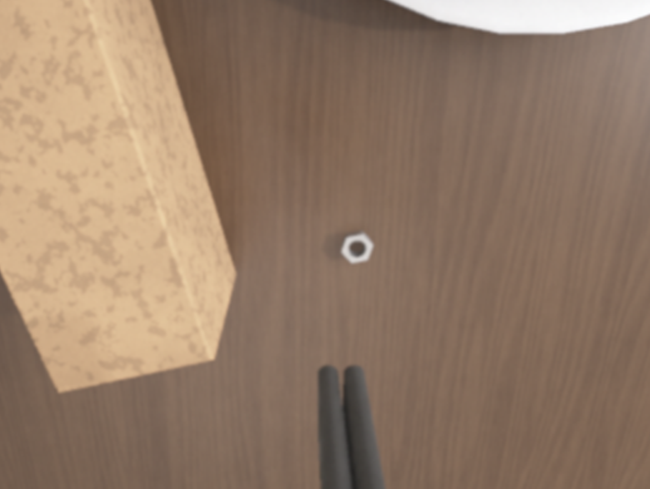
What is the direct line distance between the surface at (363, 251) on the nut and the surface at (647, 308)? Approximately 111 mm.
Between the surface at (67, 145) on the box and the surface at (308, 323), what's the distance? Roughly 115 mm in a straight line.
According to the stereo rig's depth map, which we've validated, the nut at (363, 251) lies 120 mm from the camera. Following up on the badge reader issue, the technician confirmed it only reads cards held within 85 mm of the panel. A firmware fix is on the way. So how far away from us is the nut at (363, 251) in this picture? 120 mm, as you mentioned.
